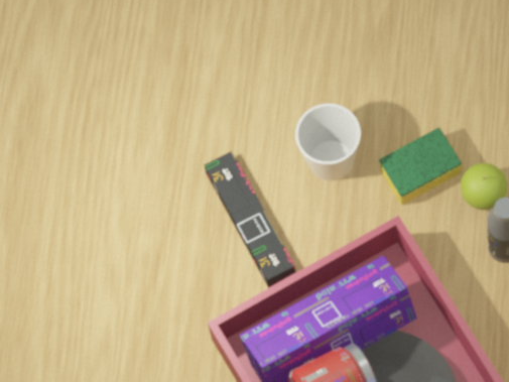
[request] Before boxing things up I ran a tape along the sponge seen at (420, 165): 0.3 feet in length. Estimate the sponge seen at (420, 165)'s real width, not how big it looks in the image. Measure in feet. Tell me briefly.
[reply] 0.2 feet
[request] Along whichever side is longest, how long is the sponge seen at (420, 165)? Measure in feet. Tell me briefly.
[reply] It's 0.3 feet.
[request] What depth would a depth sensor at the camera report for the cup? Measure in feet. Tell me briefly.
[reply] Depth: 14.4 feet.
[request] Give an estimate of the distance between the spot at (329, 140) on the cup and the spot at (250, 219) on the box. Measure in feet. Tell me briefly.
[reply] Straight line: 0.5 feet.
